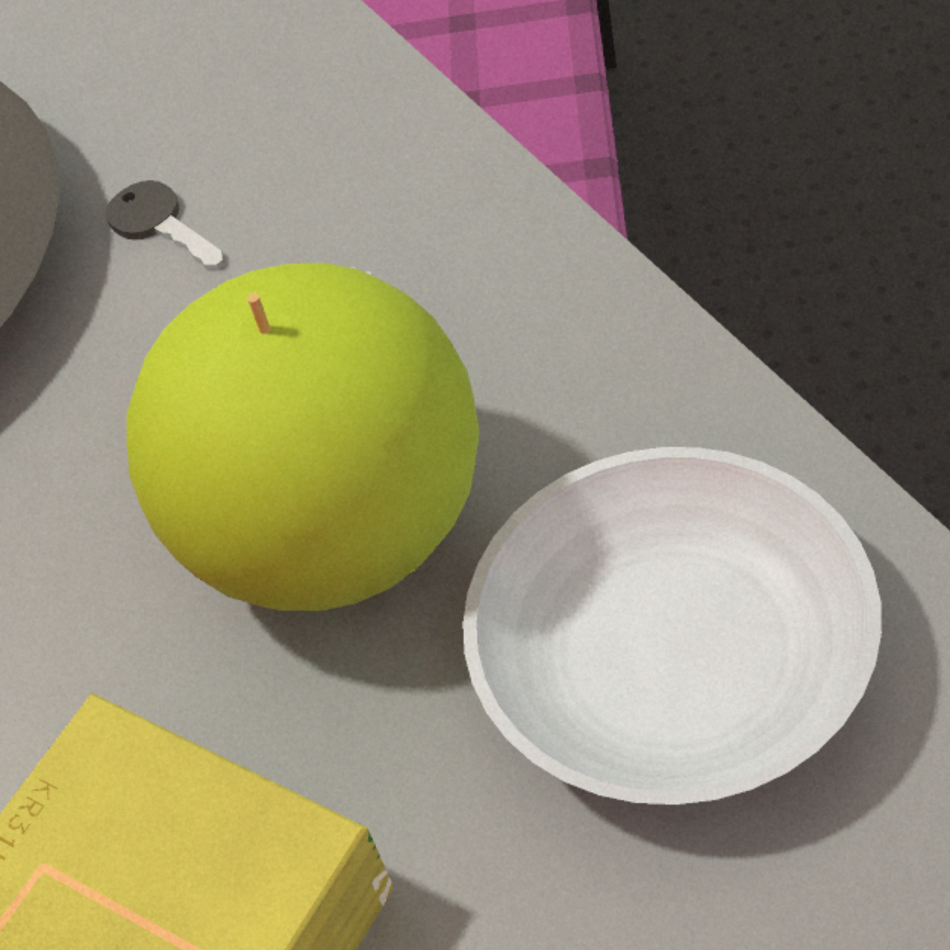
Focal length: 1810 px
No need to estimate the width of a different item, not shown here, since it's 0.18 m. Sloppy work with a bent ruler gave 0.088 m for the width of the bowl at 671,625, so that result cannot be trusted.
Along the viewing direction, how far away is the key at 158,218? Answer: 0.521 m.
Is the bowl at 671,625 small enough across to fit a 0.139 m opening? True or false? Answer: True.
